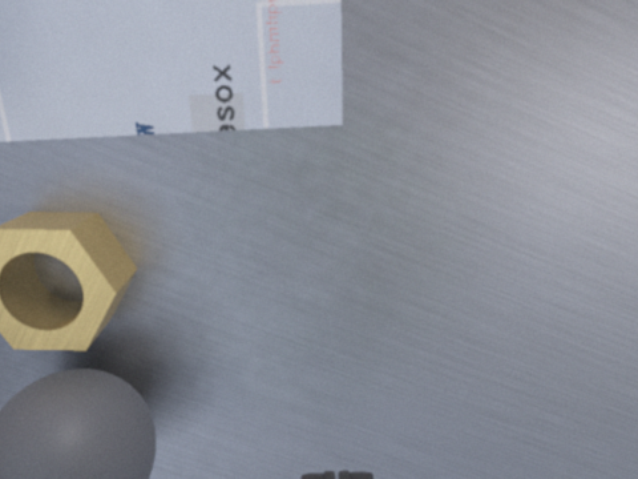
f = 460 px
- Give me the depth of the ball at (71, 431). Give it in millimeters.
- ~102 mm
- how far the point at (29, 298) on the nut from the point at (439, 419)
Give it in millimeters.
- ~125 mm
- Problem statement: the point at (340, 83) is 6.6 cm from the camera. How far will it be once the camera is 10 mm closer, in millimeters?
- 56 mm
